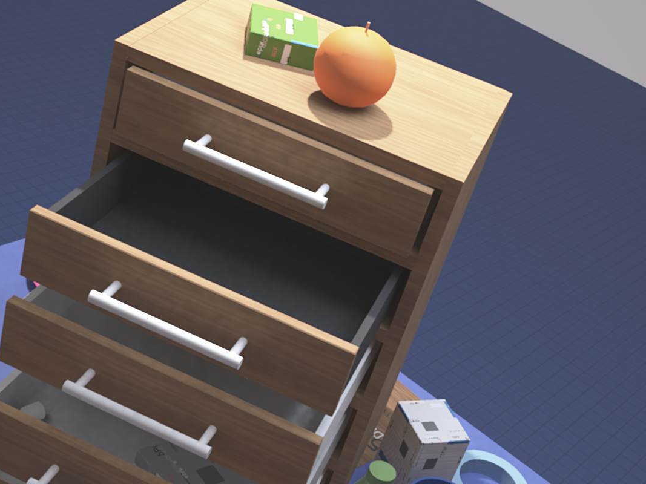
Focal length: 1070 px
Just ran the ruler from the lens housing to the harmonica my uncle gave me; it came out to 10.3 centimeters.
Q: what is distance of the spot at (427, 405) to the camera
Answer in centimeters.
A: approximately 126.4 centimeters
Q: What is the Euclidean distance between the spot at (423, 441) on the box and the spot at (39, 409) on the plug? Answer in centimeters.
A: approximately 42.6 centimeters
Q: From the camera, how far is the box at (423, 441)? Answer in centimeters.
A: approximately 120.7 centimeters
